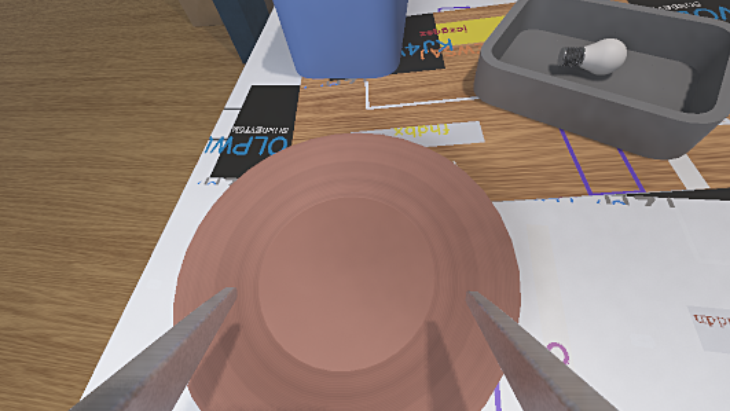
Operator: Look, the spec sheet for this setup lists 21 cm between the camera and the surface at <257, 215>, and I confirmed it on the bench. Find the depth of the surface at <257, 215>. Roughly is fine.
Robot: 21 cm
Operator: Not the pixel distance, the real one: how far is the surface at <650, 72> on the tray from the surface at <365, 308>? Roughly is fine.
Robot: about 27 cm
